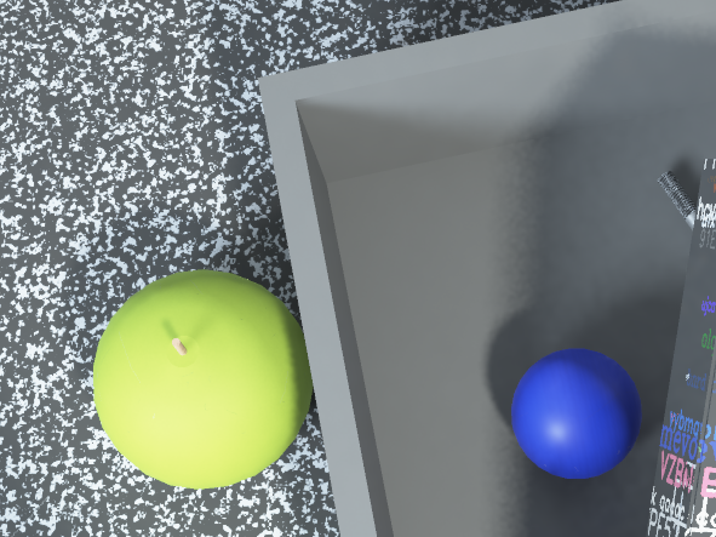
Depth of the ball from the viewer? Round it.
Approximately 0.58 m
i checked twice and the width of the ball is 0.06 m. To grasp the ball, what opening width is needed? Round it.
0.06 m
